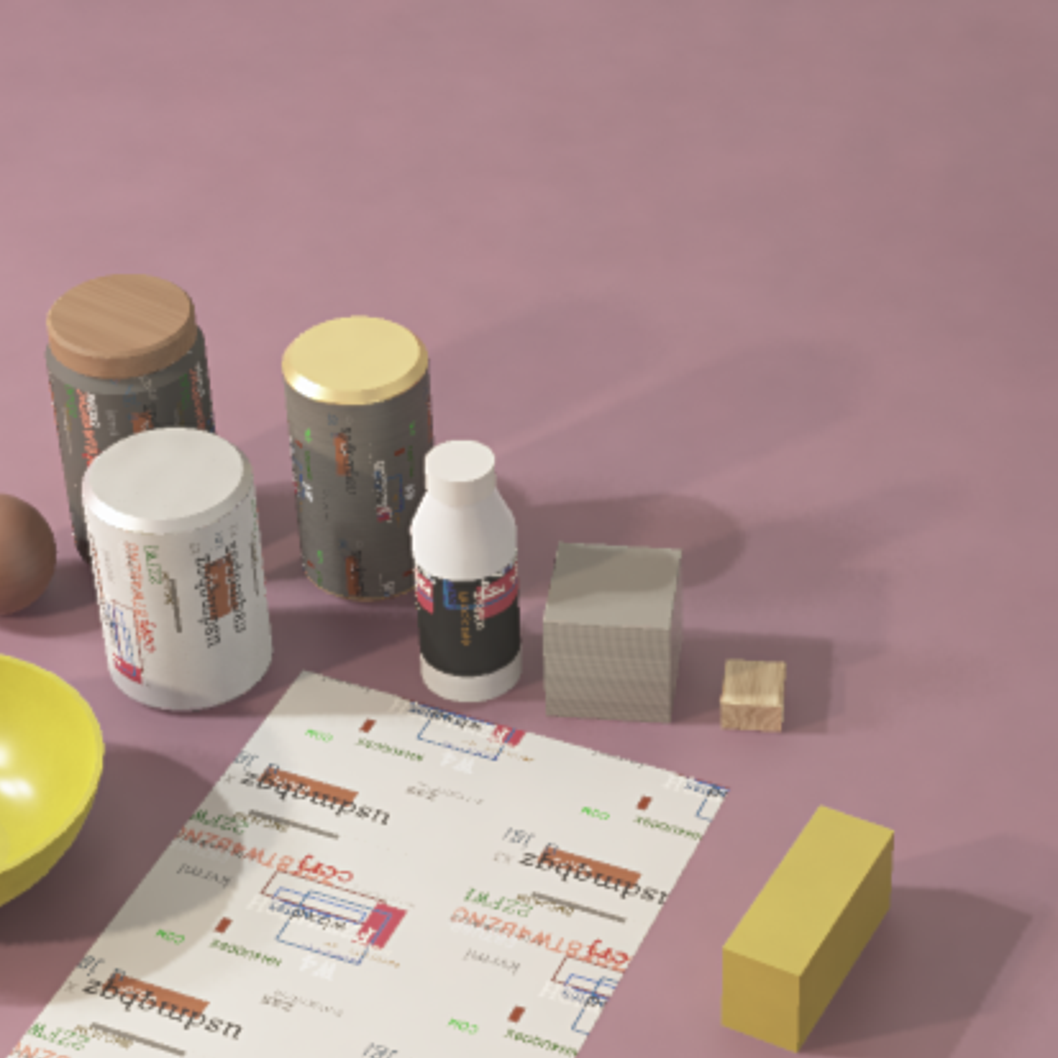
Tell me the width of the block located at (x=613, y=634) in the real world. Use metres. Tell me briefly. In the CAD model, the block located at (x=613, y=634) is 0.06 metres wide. The block located at (x=613, y=634) has a width of 0.06 metres.
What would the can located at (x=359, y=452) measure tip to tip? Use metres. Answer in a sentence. The overall length of the can located at (x=359, y=452) works out to 0.13 metres.
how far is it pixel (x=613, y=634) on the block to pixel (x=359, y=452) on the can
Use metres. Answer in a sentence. Measured in 3D, the distance from pixel (x=613, y=634) on the block to pixel (x=359, y=452) on the can is 0.15 metres.
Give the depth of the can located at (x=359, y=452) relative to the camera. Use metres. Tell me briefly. The can located at (x=359, y=452) sits 1.41 metres from the camera.
